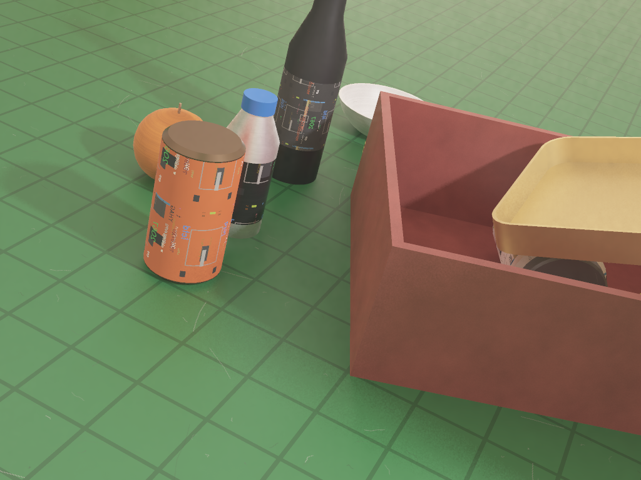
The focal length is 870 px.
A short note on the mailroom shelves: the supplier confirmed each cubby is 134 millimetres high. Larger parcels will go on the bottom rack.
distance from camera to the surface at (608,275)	897 millimetres.
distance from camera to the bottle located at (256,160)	756 millimetres.
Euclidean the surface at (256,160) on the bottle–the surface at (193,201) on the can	103 millimetres.
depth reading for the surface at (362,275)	712 millimetres.
